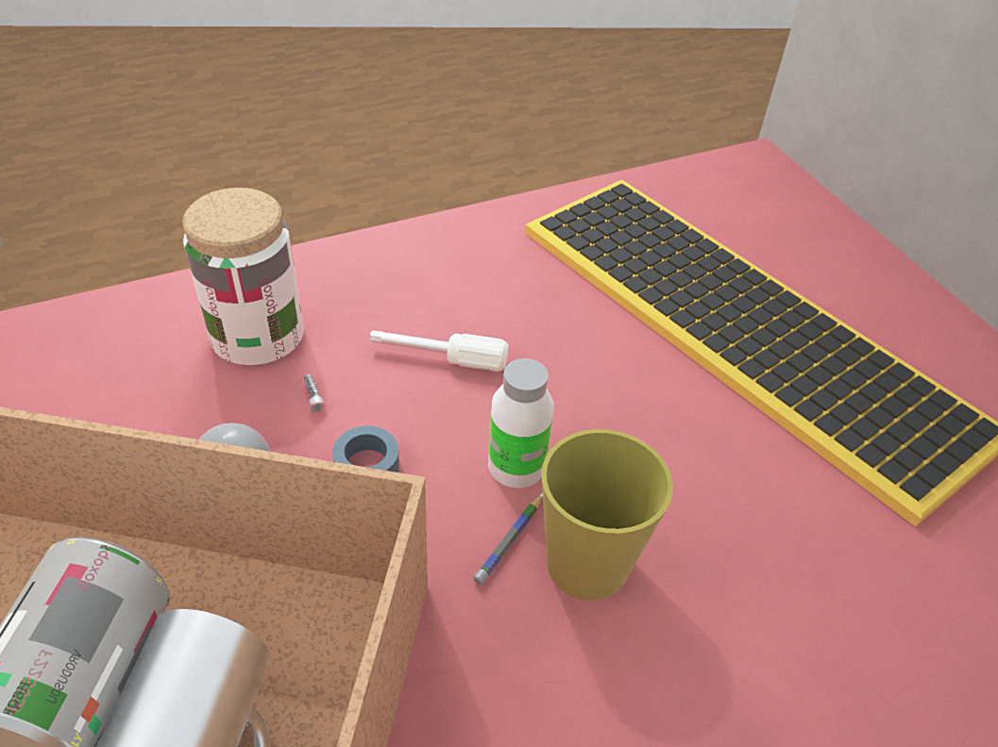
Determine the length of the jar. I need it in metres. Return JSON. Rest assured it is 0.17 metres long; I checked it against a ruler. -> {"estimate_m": 0.17}
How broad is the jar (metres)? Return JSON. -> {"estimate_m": 0.094}
